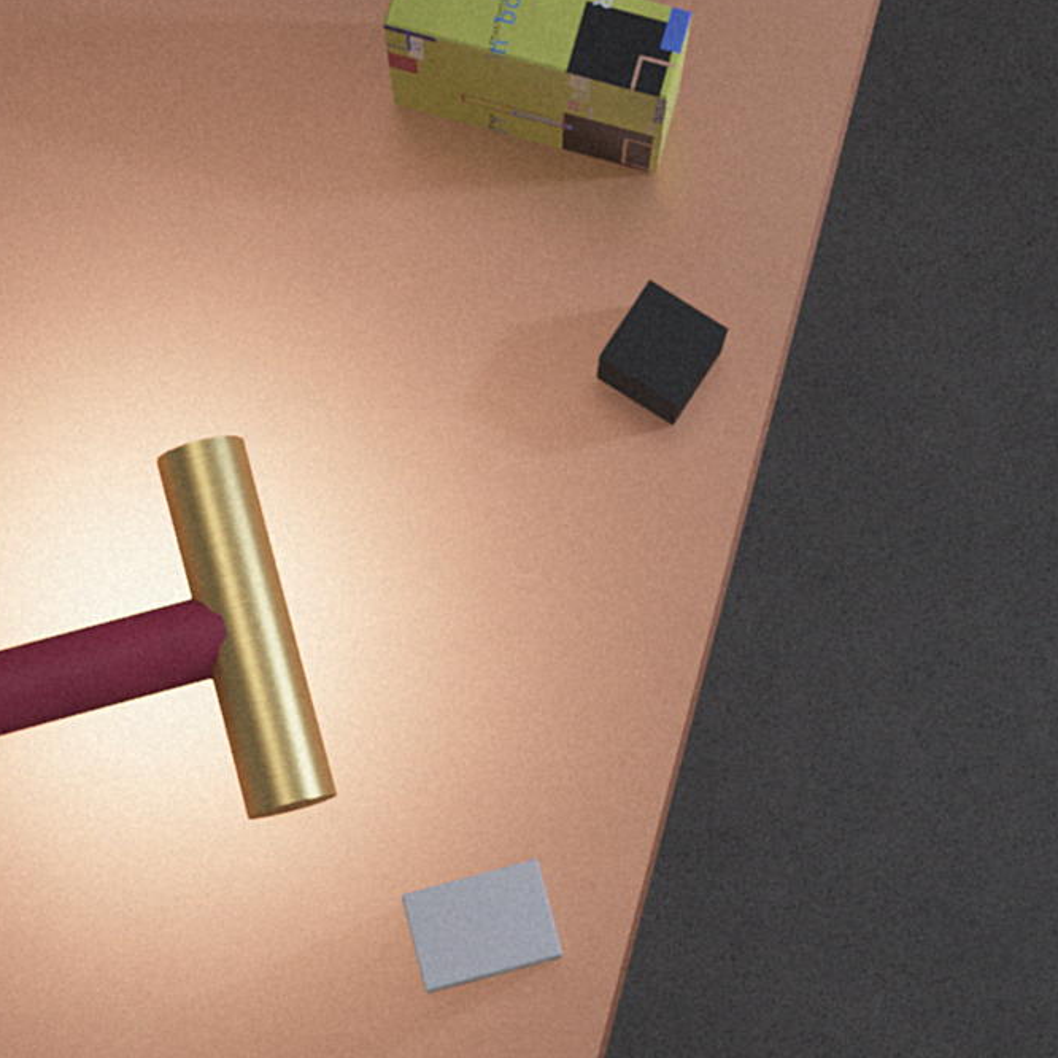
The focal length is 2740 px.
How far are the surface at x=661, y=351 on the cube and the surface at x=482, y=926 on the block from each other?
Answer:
Roughly 17.7 cm in a straight line.
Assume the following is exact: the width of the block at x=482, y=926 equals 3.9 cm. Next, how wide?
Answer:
3.9 cm wide.
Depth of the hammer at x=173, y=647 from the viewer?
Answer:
Depth: 79.4 cm.
